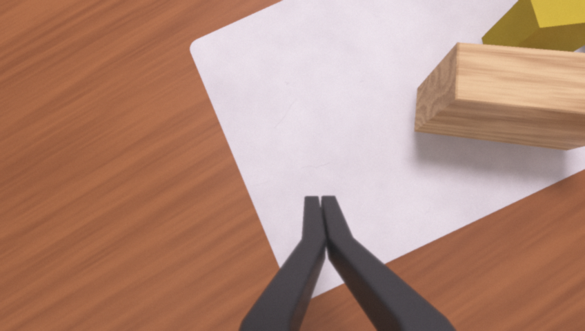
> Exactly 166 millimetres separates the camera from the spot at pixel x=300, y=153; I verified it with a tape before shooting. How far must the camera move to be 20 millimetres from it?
146 millimetres
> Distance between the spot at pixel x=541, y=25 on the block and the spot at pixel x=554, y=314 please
166 millimetres
